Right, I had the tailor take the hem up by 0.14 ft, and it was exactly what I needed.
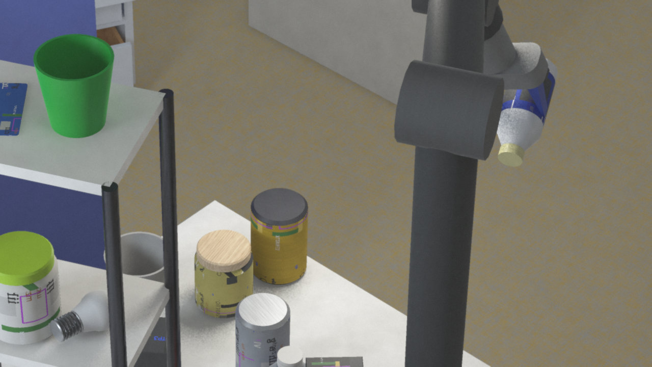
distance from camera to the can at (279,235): 8.4 ft
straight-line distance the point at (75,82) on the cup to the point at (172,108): 0.5 ft
